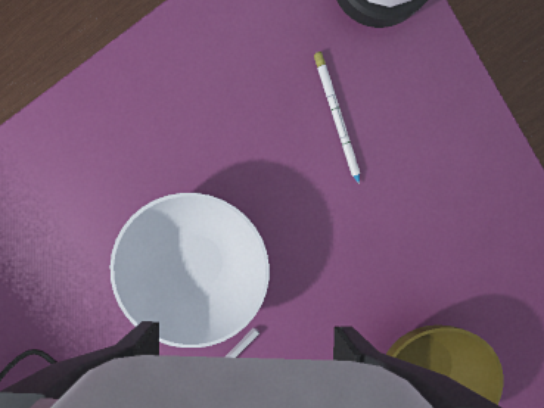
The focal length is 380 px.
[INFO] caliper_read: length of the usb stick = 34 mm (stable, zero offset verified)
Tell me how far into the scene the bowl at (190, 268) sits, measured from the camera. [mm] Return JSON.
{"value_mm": 355}

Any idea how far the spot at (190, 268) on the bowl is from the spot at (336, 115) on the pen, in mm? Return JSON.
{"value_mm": 194}

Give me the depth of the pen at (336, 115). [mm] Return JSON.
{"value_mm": 358}

